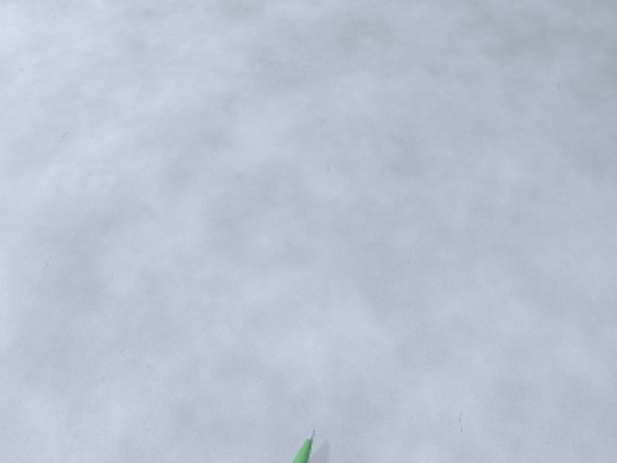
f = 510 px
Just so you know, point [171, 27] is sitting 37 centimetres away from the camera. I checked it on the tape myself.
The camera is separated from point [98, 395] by 23.1 centimetres.
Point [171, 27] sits 37 centimetres from the camera.
